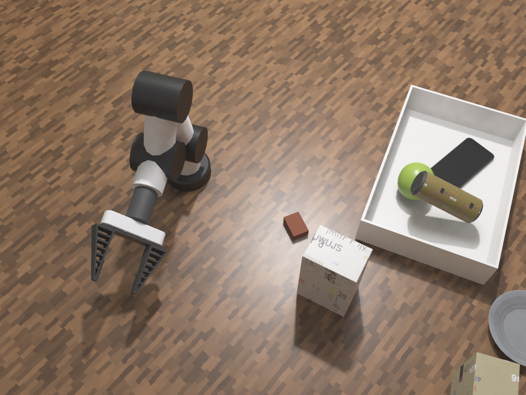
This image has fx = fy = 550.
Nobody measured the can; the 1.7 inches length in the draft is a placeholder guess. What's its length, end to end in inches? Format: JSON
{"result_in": 5.5}
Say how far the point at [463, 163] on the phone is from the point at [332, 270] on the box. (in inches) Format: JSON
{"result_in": 19}
